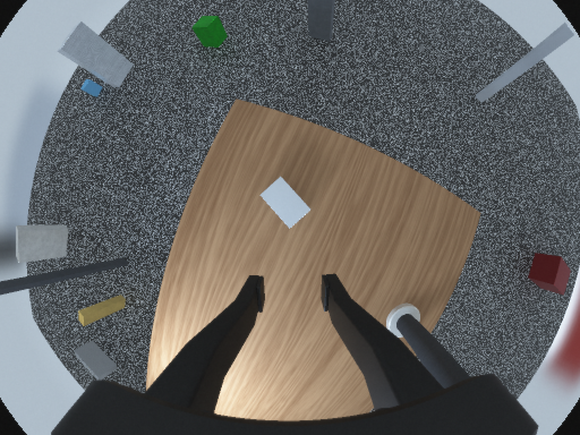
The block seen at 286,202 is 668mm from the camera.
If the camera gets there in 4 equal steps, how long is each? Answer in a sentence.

Going by the figure you gave, it's 167mm.

